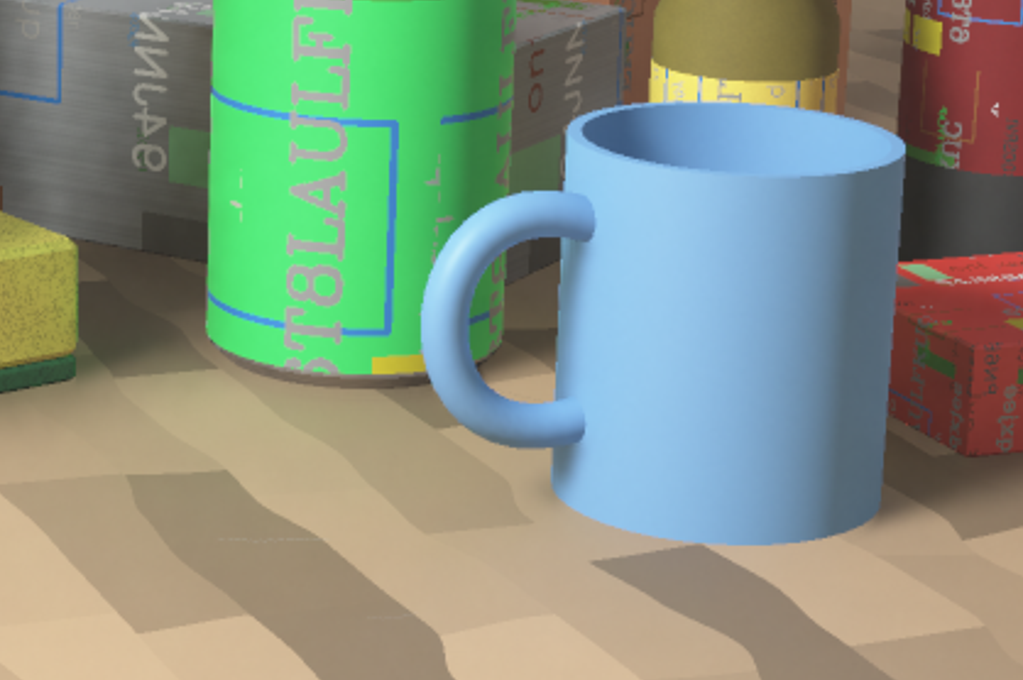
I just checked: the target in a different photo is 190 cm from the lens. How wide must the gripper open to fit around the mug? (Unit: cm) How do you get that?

Distance: about 69.0 cm
Opposite edges: (425, 301), (891, 335)
Span in the image = sqrt((891 - 425)^2 + (335 - 301)^2) = 467 px
Focal length: about 3280 px
True span = distance * span in the image / focal length = 69.0 * 467 / 3280 = 9.8 cm
